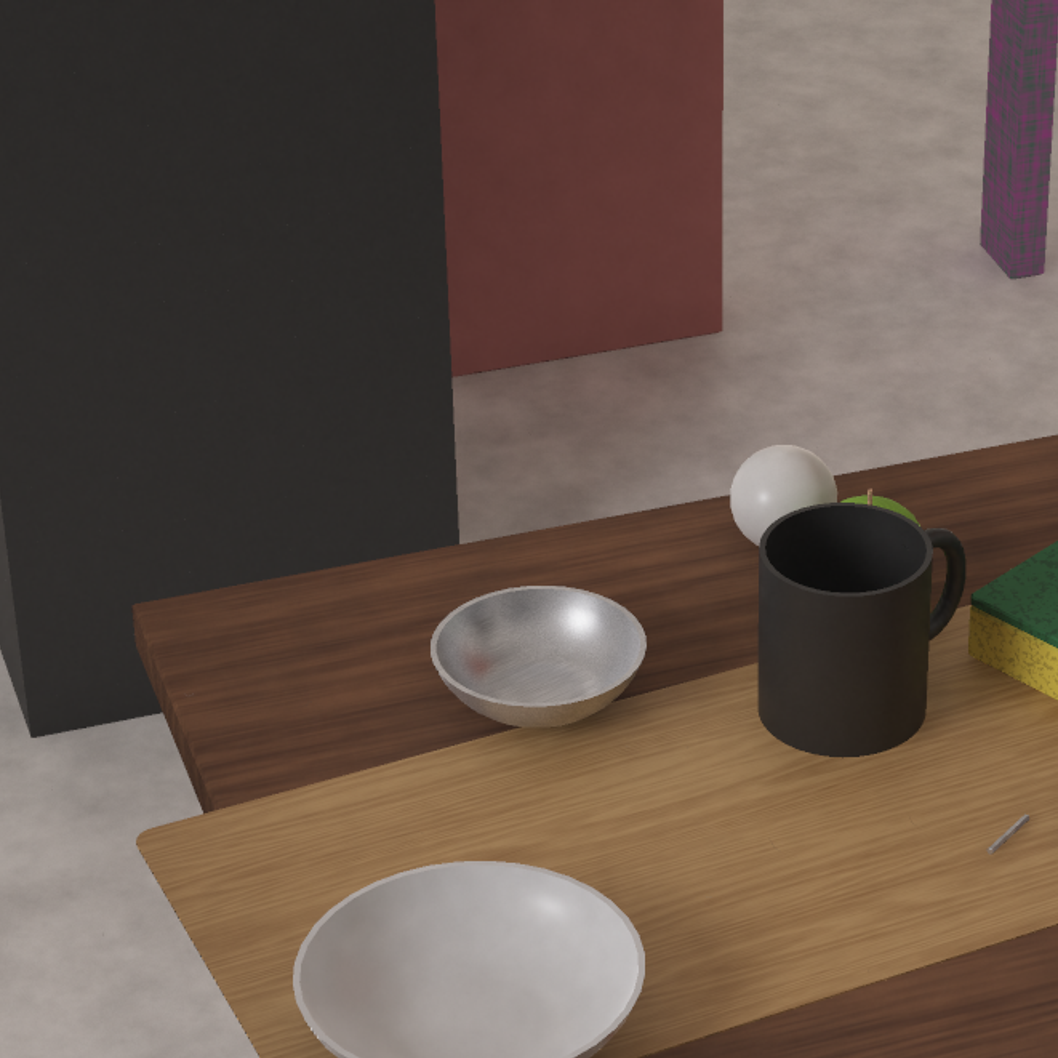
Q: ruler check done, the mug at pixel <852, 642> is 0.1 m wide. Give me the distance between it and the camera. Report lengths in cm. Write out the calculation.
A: True span = 10.0 cm (from the question)
Edge pixels: (760, 628), (940, 631)
Apparent span = √((940 − 760)² + (631 − 628)²) = 180 px
Focal length ≈ 3630 px
Depth = focal length × true span ÷ apparent span = 3630 × 10.0 ÷ 180 = 201.7 cm
